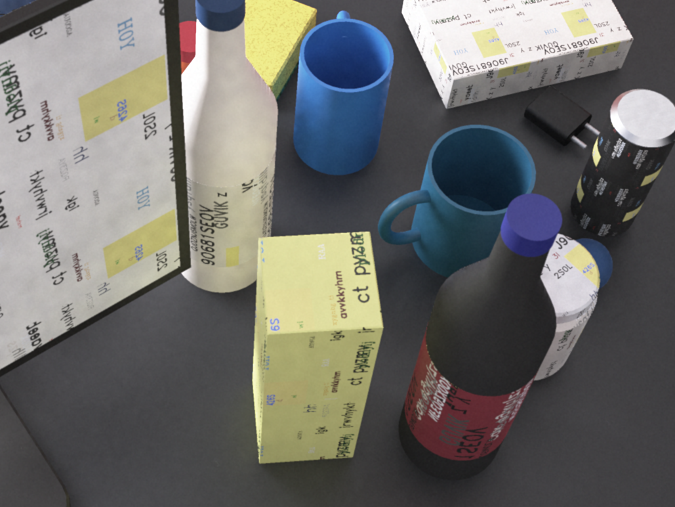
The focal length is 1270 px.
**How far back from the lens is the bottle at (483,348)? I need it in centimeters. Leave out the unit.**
75.6

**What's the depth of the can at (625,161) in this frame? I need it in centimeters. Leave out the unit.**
94.9

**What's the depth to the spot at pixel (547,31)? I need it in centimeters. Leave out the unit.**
109.3

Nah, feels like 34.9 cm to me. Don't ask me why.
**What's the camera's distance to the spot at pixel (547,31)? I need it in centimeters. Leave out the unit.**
109.3

